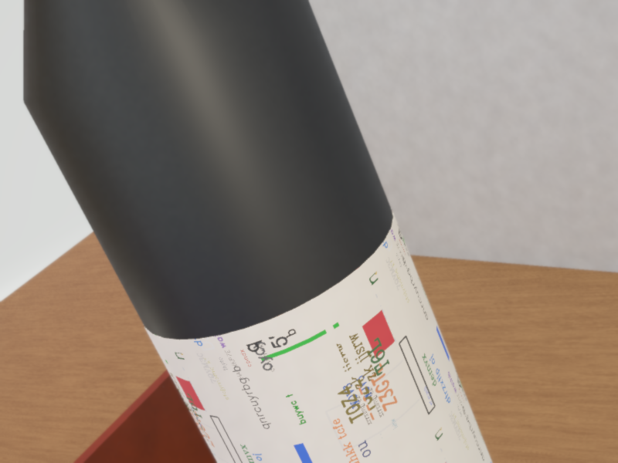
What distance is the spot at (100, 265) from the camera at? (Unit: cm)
546.2
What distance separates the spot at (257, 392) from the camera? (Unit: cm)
25.9
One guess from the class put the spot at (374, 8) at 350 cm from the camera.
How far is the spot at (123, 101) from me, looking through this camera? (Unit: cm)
22.6
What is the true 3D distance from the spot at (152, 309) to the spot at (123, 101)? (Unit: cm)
6.6
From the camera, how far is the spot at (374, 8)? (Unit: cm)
326.3
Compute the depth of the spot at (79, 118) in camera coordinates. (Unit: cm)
23.2
